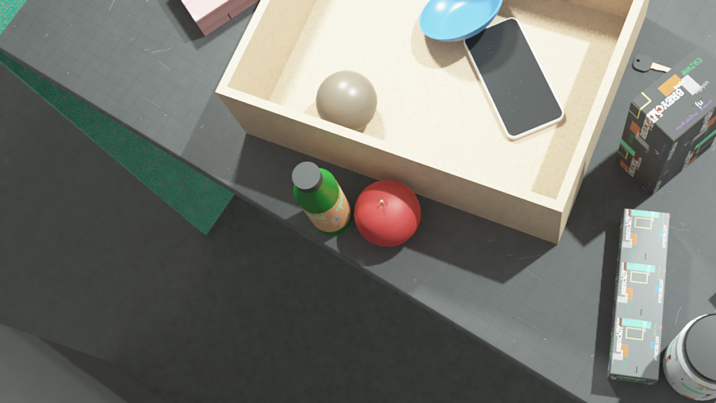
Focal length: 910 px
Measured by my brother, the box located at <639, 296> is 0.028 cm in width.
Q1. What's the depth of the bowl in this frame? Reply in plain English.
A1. Estimated at 111 cm.

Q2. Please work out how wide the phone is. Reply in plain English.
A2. 7.1 cm wide.

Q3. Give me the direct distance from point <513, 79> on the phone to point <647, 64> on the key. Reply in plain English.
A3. ~15.4 cm

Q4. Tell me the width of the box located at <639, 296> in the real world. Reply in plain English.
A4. I think there's been a mix-up: it looks like 5 cm, not 0.028 cm.

